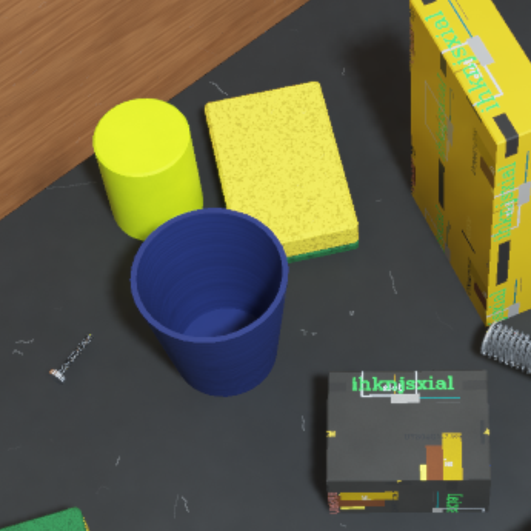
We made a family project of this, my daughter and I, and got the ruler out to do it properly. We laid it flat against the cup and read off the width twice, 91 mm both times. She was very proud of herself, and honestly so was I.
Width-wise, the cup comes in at 91 mm.
